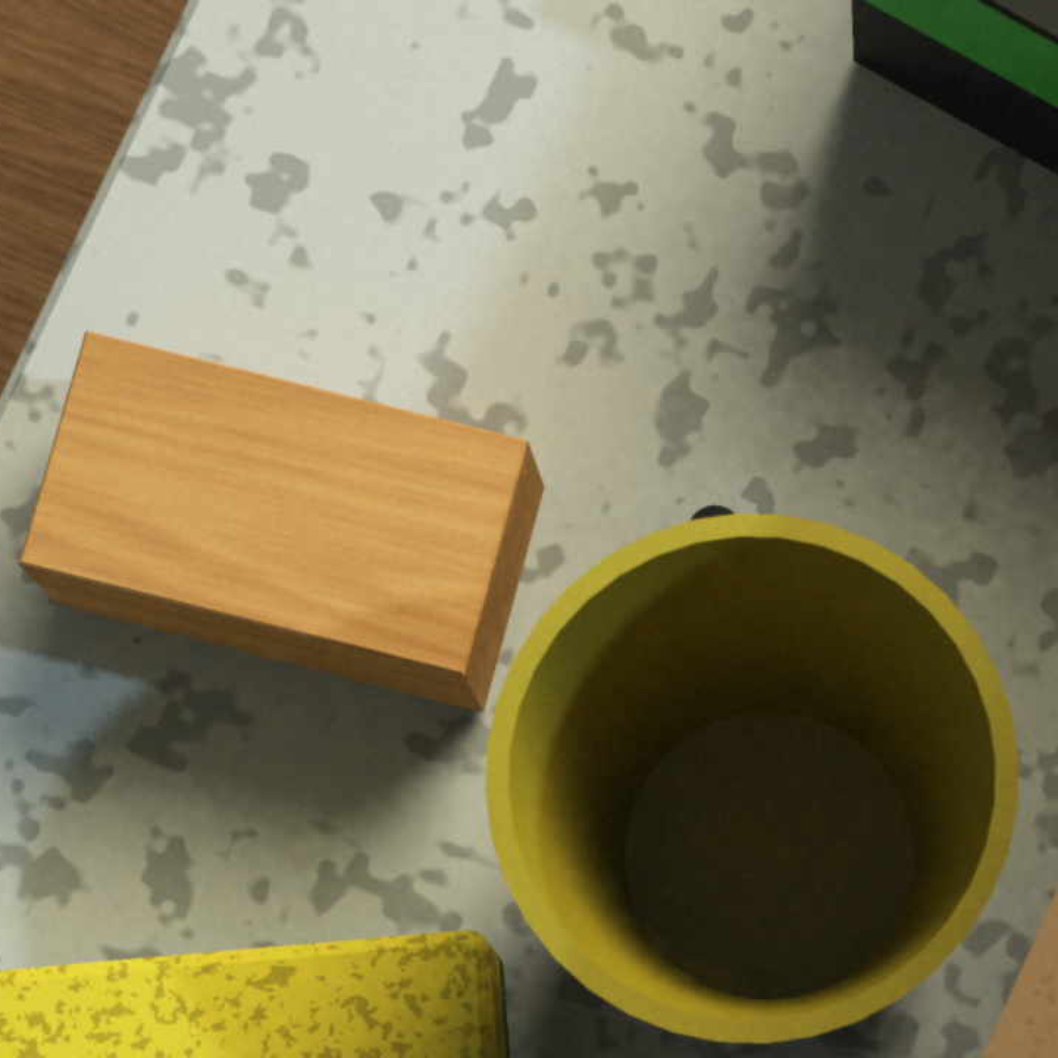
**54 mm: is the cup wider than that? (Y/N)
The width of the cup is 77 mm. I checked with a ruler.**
Y

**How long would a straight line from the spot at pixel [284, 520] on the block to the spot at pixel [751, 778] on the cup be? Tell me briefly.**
89 mm

